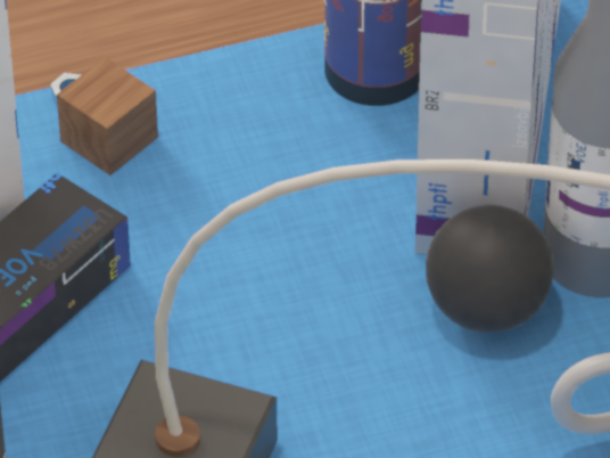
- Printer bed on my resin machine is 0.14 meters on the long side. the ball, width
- about 0.07 meters
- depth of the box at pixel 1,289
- about 1.96 meters
